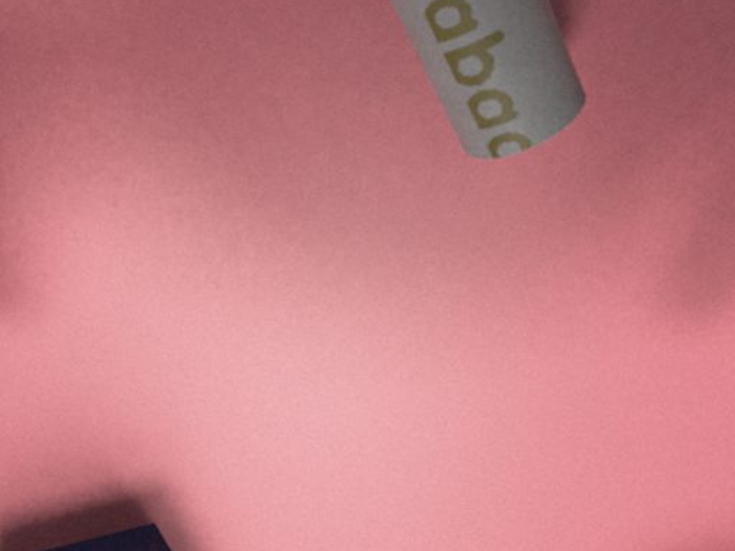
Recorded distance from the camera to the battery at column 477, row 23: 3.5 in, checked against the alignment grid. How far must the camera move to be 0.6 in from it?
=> 2.9 in
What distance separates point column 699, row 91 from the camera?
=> 4.3 in
